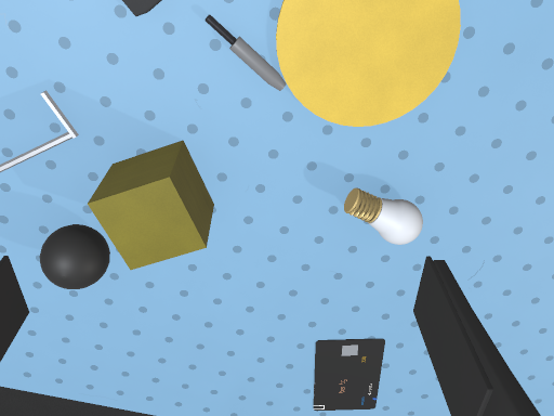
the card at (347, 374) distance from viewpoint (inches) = 14.9
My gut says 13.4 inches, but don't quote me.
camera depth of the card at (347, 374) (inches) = 14.9
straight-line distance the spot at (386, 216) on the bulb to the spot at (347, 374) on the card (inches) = 6.6
